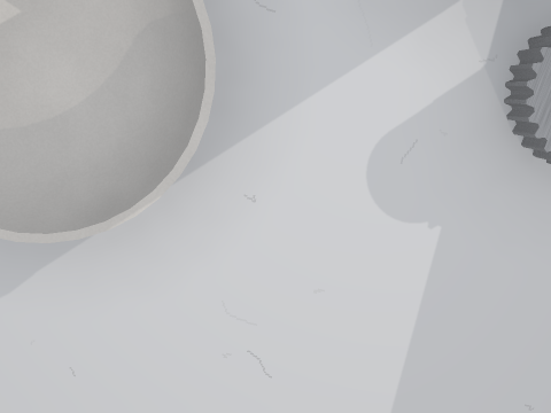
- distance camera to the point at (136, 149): 9.2 in.
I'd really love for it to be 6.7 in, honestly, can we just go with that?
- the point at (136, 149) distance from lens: 9.2 in.
